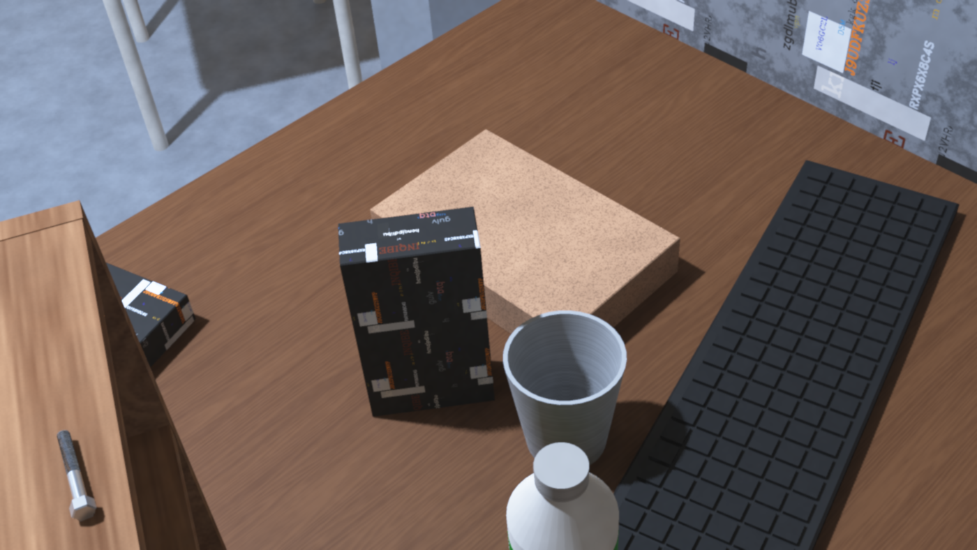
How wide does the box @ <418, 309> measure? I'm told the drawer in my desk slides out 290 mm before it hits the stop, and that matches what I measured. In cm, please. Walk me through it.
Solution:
Depth ≈ 77.2 cm
Opposite edges: (351, 320), (485, 303)
Span in the image = √((485 − 351)² + (320 − 303)²) = 135 px
Focal length ≈ 1150 px
Real span = depth × span in the image ÷ focal length = 77.2 × 135 ÷ 1150 = 9.1 cm
